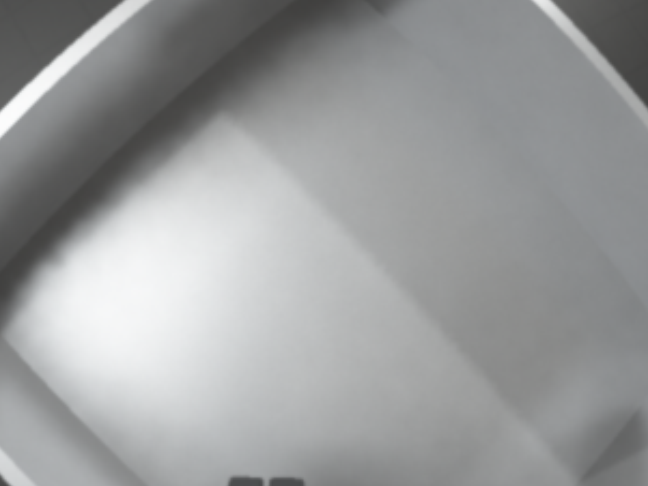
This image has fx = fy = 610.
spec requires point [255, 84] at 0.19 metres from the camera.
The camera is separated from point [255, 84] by 0.164 metres.
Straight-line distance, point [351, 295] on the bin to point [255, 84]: 0.063 metres.
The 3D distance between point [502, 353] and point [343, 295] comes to 0.048 metres.
